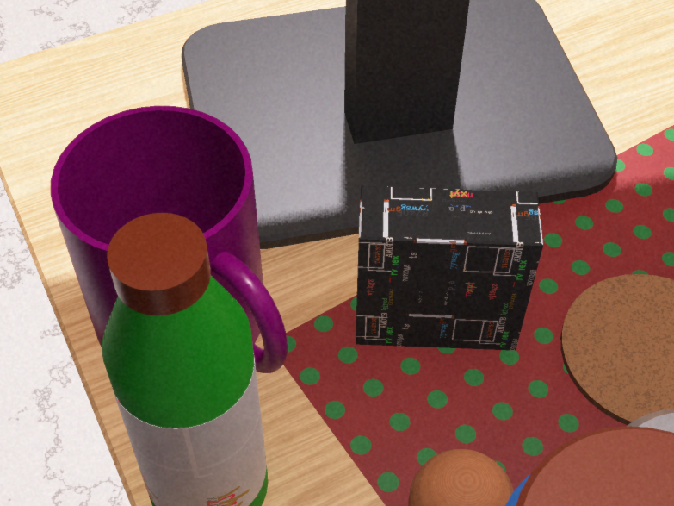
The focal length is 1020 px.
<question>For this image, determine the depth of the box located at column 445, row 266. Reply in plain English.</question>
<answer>The box located at column 445, row 266 has a depth from the camera of 0.428 meters.</answer>
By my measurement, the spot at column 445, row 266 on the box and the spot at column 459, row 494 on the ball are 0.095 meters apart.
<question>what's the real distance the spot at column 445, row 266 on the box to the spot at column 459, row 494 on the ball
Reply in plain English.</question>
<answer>As the crow flies, the spot at column 445, row 266 on the box to the spot at column 459, row 494 on the ball is 0.095 meters.</answer>
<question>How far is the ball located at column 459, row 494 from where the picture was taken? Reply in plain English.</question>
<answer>Measured from the camera, the ball located at column 459, row 494 is 0.388 meters away.</answer>
